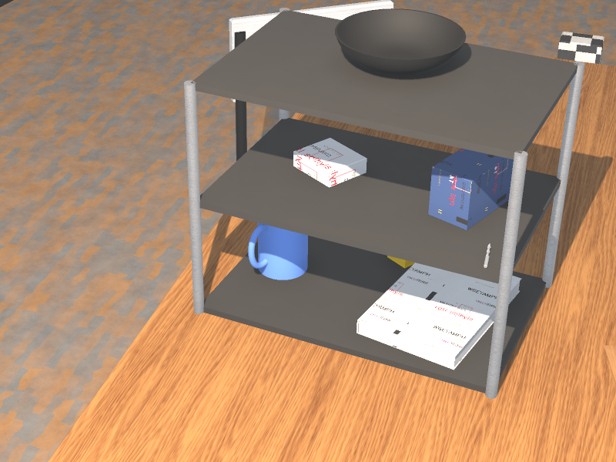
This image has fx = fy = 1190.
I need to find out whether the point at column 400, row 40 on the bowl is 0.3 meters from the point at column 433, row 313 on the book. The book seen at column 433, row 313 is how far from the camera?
I'd estimate 1.78 meters.
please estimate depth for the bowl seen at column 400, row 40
Somewhere near 1.74 meters.
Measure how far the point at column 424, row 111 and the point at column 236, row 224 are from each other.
Estimated: 0.58 meters.
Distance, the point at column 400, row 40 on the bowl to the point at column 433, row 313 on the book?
That's roughly 0.41 meters.
